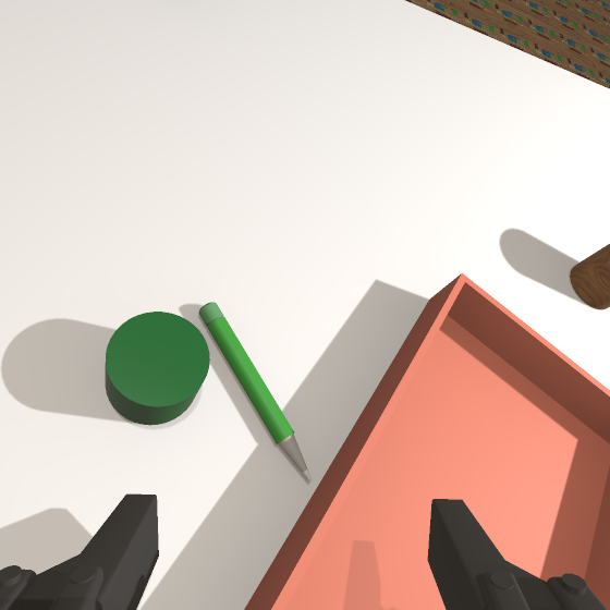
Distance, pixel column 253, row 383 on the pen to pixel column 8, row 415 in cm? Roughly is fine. 9 cm
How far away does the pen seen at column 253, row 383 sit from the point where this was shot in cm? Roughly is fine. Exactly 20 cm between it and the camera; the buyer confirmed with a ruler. 20 cm
